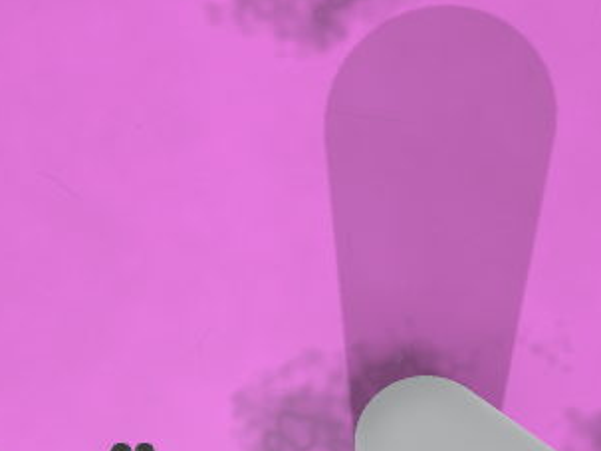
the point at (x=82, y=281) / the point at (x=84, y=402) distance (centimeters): 4.5
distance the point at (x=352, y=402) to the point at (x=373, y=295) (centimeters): 4
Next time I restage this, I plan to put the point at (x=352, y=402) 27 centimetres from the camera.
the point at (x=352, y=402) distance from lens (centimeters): 27.1
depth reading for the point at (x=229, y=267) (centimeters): 26
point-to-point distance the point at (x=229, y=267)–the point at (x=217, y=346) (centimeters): 2.9
